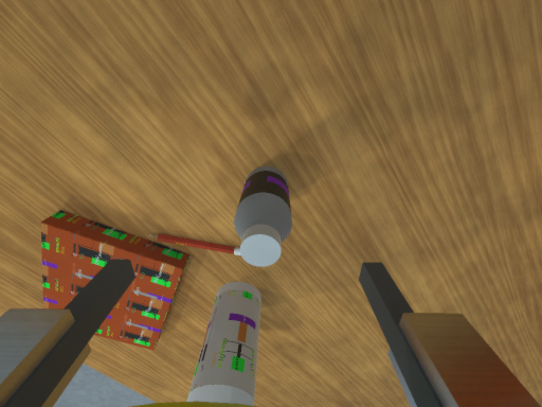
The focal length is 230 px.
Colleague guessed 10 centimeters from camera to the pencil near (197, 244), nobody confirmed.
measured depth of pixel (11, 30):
20.5 centimeters.
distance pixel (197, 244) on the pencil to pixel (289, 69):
22.7 centimeters.
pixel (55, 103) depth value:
23.2 centimeters.
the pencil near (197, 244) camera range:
30.1 centimeters.
